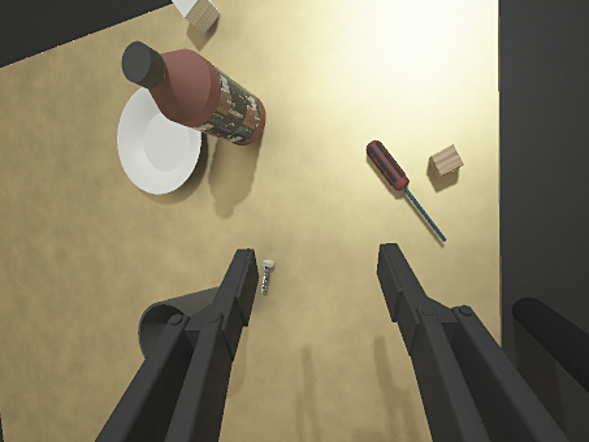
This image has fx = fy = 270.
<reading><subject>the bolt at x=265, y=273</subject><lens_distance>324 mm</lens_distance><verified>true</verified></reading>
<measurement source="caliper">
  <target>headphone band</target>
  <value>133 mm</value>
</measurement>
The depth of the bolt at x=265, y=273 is 324 mm.
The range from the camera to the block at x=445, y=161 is 235 mm.
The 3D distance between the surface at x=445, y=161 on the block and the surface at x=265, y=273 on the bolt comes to 223 mm.
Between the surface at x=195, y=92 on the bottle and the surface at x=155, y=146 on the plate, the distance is 190 mm.
